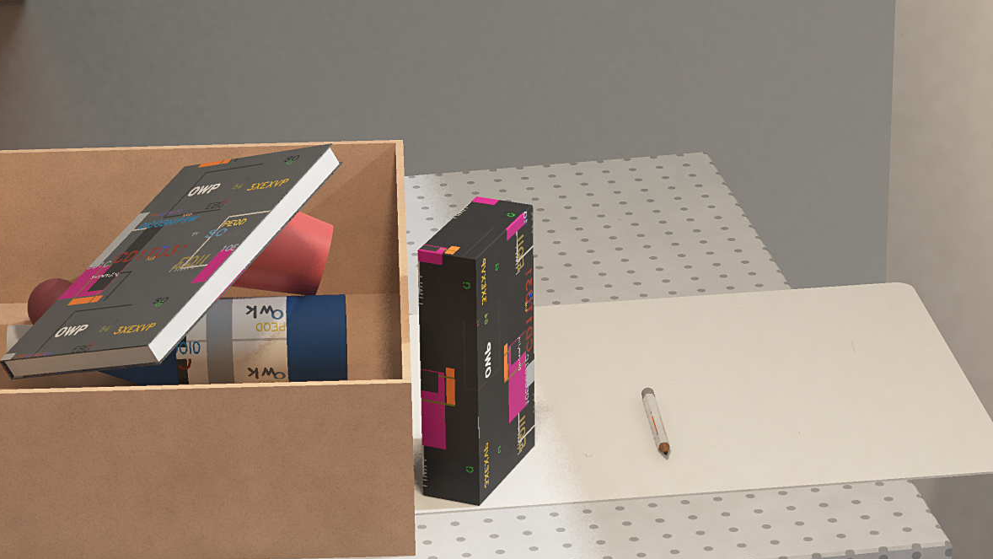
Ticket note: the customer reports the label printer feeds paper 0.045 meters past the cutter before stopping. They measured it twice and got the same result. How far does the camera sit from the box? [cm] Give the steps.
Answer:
True size ≈ 19.7 cm
Edges: (475, 198), (477, 505)
Size in pixels = √((477 − 475)² + (505 − 198)²) = 307 px
Focal length ≈ 3660 px
Depth = focal length × true size / size in pixels = 3660 × 19.7 / 307 = 234.9 cm
